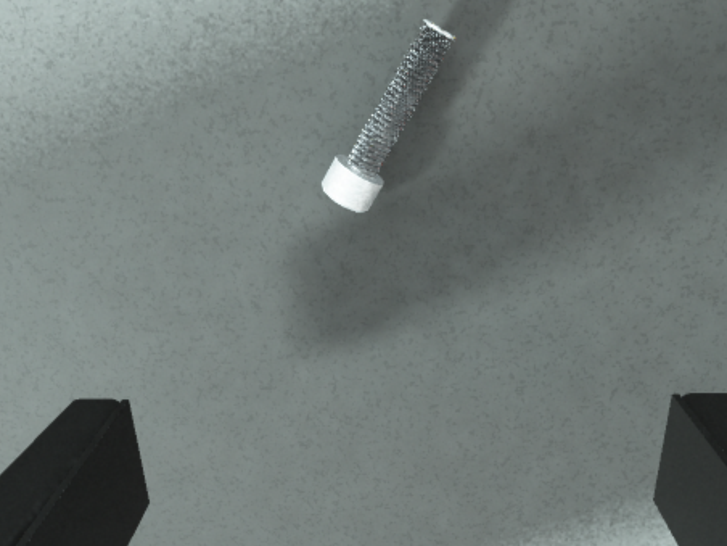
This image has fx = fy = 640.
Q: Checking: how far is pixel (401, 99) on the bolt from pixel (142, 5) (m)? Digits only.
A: 0.045
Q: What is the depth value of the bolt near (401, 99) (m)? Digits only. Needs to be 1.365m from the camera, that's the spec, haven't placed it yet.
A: 0.104
